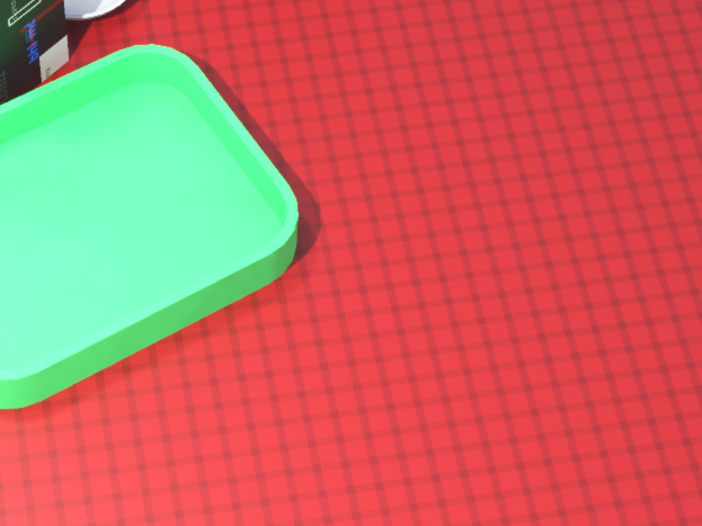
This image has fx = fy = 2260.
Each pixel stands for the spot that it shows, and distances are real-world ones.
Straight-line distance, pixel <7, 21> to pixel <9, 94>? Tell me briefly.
It comes to 0.07 m.
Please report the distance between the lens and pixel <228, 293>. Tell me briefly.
Roughly 1.39 m.
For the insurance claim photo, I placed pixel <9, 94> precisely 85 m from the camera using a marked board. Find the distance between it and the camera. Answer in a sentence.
It looks closer to 1.46 m, so I'd double-check that 85 m.
